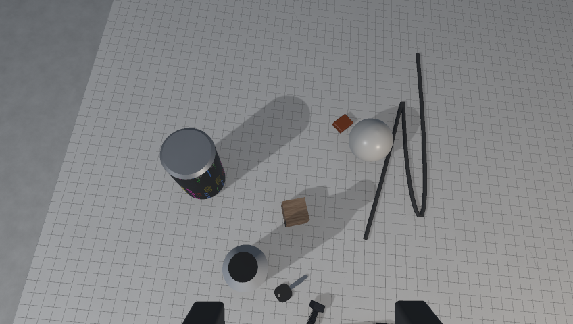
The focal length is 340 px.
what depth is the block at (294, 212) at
Approximately 0.482m
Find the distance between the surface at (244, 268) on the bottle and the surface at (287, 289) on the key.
Approximately 0.156m
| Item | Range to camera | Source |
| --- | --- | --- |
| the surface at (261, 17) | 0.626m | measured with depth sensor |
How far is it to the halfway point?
0.313m
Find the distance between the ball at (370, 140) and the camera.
Approximately 0.492m
